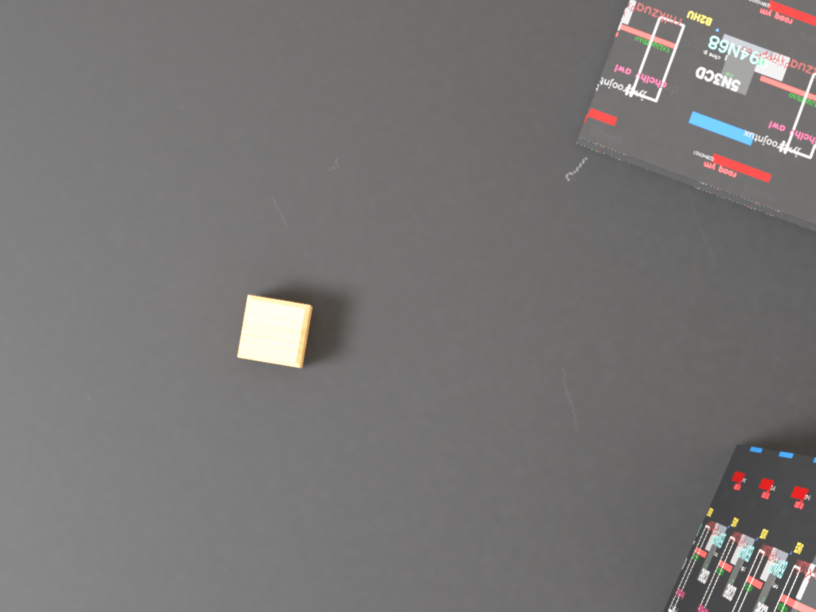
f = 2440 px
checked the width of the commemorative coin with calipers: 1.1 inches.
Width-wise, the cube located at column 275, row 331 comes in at 0.8 inches.
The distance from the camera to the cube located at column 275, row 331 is 30.7 inches.
